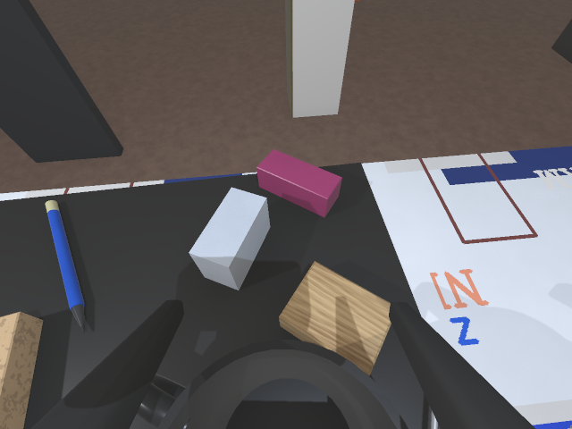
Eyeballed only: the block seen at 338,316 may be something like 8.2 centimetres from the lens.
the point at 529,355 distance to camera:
17.9 centimetres
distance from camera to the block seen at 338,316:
17 centimetres
